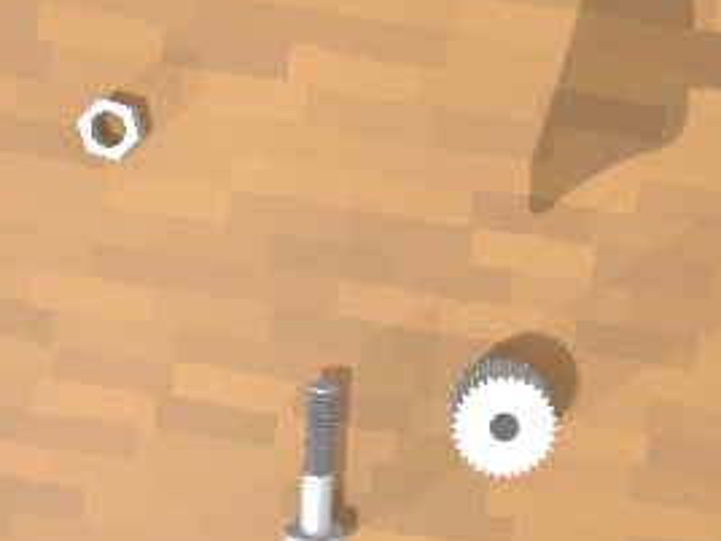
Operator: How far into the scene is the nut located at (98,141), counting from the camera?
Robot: 27.6 centimeters
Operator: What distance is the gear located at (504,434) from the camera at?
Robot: 26.7 centimeters
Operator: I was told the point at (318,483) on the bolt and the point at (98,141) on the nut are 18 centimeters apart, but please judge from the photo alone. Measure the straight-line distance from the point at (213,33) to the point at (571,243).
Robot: 10.2 centimeters
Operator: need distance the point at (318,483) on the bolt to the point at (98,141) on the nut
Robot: 10 centimeters
